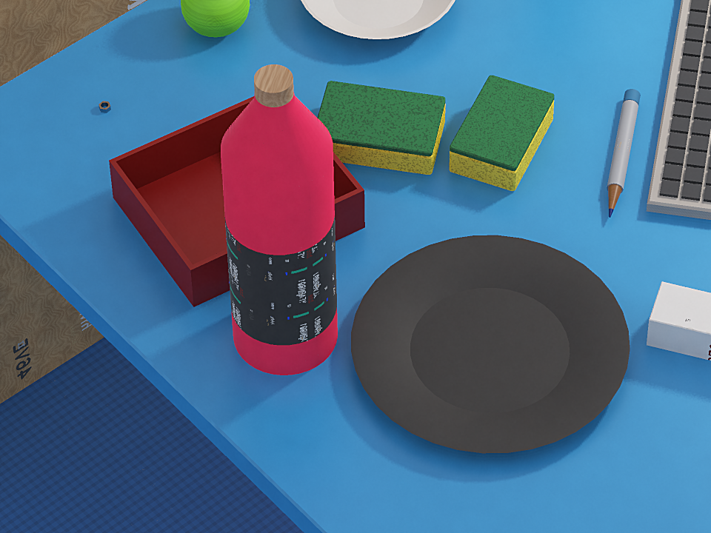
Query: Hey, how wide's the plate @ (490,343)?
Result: About 0.23 meters
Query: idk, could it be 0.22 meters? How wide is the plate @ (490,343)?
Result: About 0.23 meters
